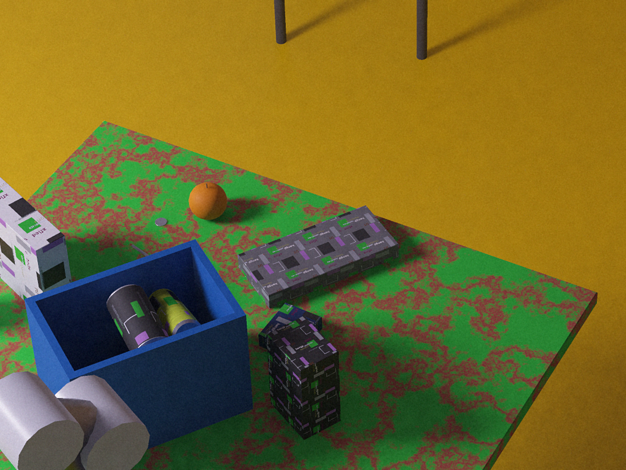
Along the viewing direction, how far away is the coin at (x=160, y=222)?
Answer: 3.75 meters.
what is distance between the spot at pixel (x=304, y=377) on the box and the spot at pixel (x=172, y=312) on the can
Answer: 0.25 meters.
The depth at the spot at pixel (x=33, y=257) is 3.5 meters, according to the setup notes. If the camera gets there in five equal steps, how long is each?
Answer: 0.7 meters.
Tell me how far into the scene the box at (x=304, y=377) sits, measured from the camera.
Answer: 3.28 meters.
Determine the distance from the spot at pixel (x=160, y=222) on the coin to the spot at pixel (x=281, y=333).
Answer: 0.54 meters.
